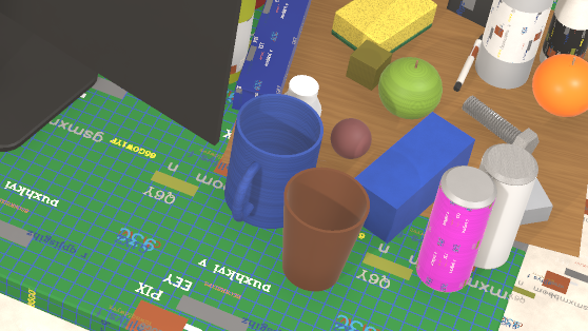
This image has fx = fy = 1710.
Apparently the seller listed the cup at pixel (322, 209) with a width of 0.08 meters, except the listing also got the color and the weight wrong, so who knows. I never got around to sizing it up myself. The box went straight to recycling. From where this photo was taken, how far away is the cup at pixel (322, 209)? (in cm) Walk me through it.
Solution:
Real span: about 7.2 cm
Endpoints: (284, 228), (360, 230)
Span in the image = sqrt((360 - 284)^2 + (230 - 228)^2) = 76 px
Depth = focal length * real span / span in the image = 1710 * 7.2 / 76 = 162.0 cm
